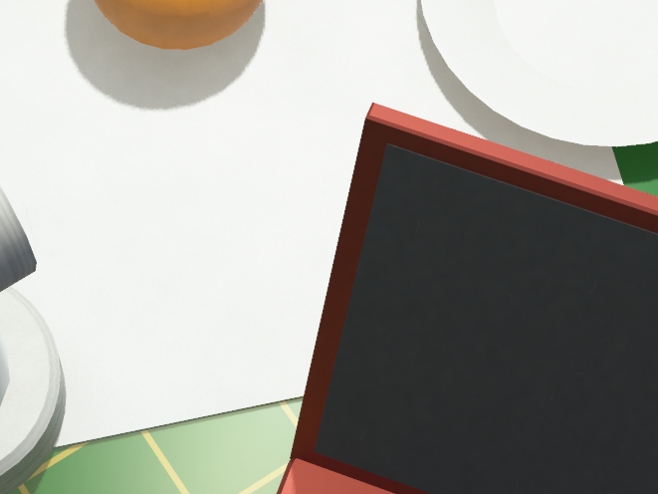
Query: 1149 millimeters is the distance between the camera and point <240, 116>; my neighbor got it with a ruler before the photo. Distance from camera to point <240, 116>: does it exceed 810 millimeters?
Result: Yes.
